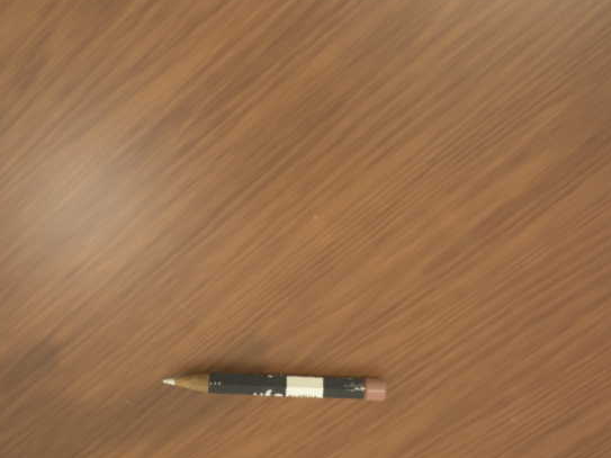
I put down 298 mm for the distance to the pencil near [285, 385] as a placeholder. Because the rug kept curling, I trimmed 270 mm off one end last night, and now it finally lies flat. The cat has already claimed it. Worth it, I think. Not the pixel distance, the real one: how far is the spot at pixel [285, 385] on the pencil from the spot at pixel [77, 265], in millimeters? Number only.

99

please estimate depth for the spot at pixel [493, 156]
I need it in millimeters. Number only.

235

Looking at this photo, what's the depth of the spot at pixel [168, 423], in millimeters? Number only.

271

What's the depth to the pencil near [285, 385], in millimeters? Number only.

257

